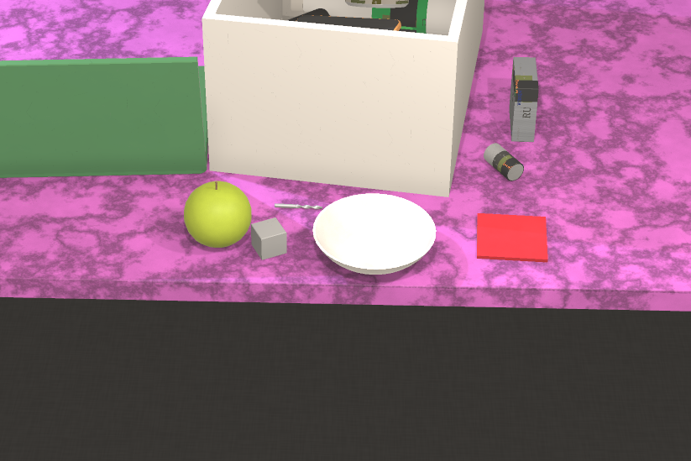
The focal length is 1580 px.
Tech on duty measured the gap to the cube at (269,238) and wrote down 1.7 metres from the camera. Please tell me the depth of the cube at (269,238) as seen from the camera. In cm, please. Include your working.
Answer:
Distance = 170.0 cm (your figure)
Answer: 170.0 cm
